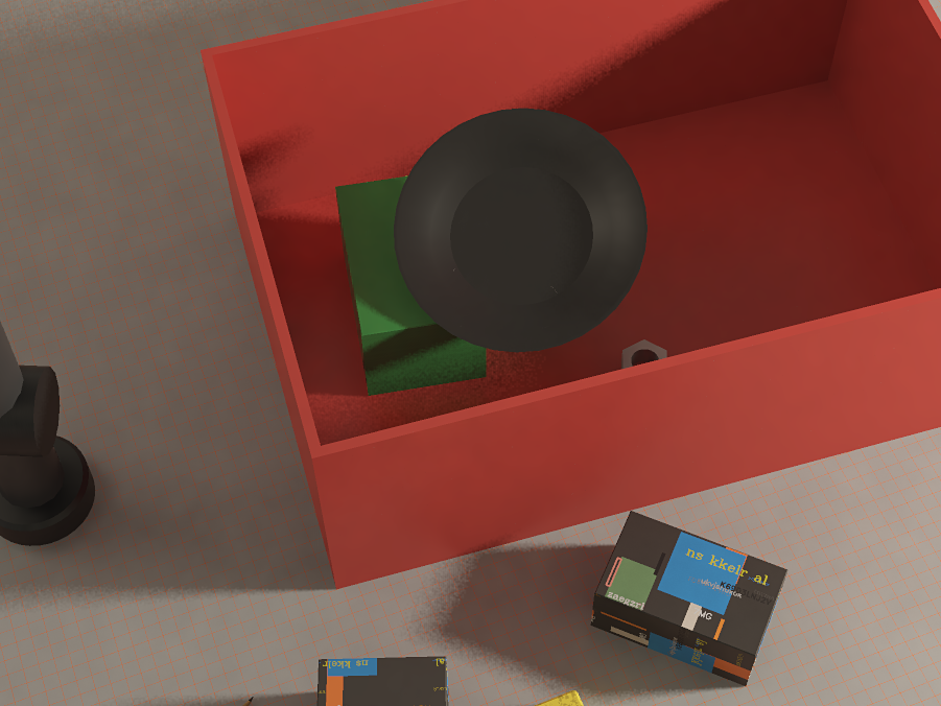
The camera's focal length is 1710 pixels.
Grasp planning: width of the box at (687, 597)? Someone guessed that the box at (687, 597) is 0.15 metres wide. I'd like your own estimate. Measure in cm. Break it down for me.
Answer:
Distance from the camera ~ 132.5 cm
Opposite edges: (605, 567), (766, 628)
Apparent span = sqrt((766 - 605)**2 + (628 - 567)**2) = 172 px
True span = distance from the camera * apparent span / focal length = 132.5 * 172 / 1710 = 13.3 cm
